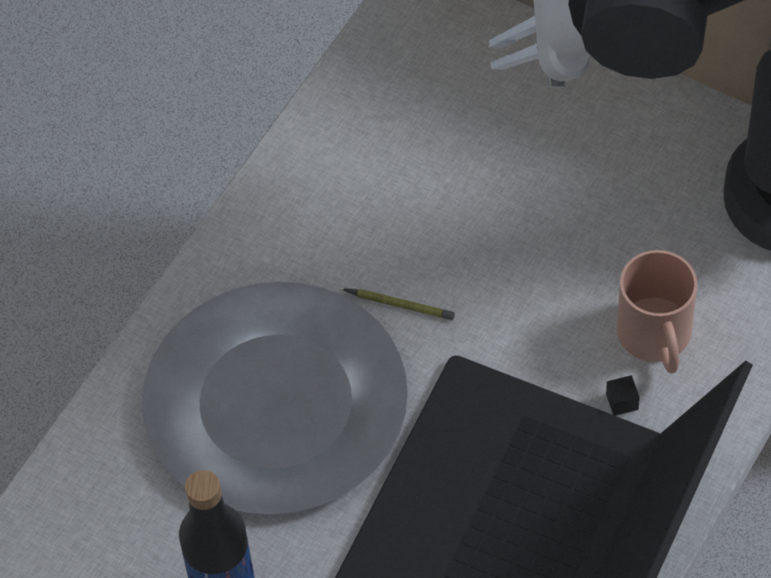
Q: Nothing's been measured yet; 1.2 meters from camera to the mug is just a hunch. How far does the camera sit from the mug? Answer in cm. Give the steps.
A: True size ≈ 7.3 cm
Edges: (618, 306), (693, 315)
Size in the image = √((693 − 618)² + (315 − 306)²) = 76 px
Focal length ≈ 2700 px
Distance from the camera = focal length × true size ÷ size in the image = 2700 × 7.3 ÷ 76 = 259.3 cm
